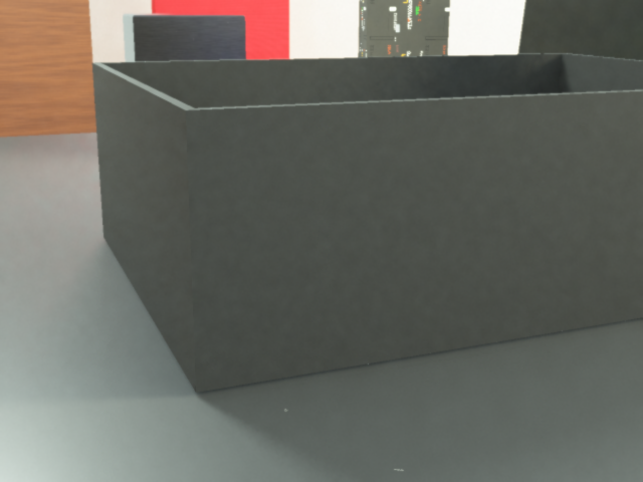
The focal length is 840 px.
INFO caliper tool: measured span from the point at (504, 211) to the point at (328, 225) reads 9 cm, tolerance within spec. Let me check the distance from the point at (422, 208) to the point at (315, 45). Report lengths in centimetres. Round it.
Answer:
322 cm
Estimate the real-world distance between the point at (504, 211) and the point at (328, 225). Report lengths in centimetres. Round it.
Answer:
The stated value is 9 cm.
